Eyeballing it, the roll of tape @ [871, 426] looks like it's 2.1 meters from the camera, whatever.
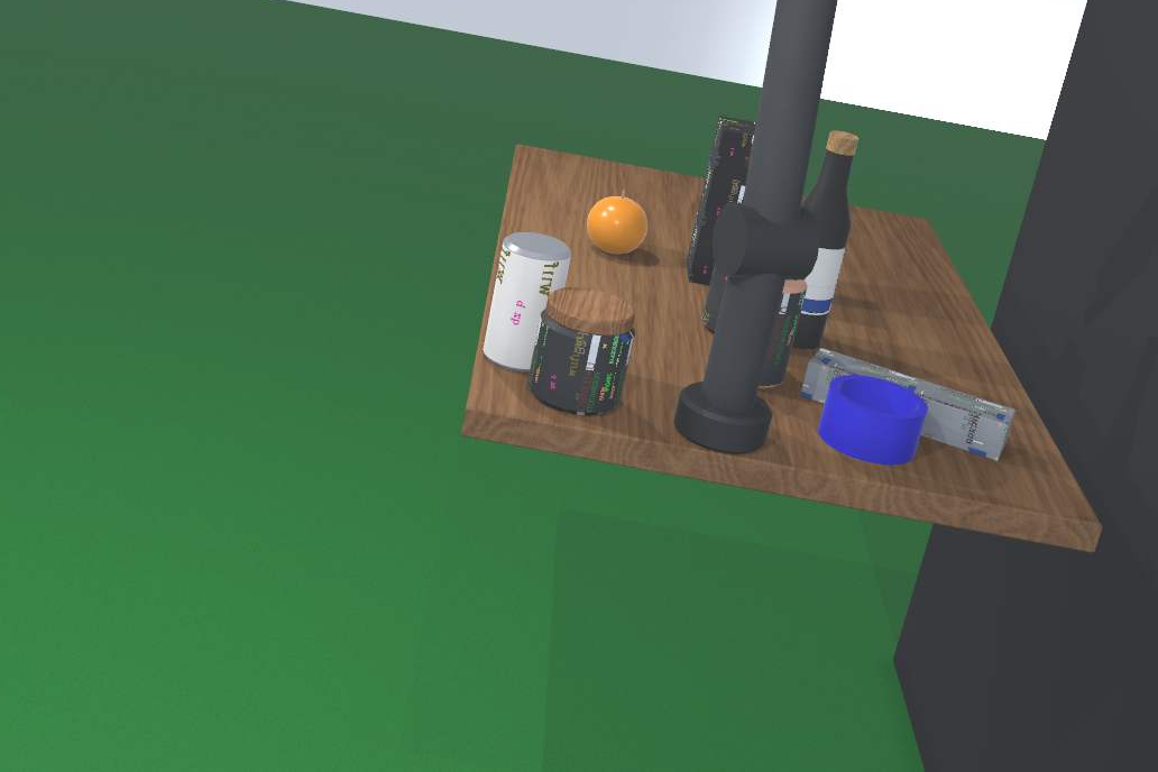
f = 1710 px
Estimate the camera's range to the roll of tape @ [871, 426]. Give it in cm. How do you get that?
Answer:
Real size ≈ 9.0 cm
Endpoints: (823, 406), (920, 432)
Apparent size = sqrt((920 - 823)^2 + (432 - 406)^2) = 100 px
Distance = focal length * real size / apparent size = 1710 * 9.0 / 100 = 153.9 cm
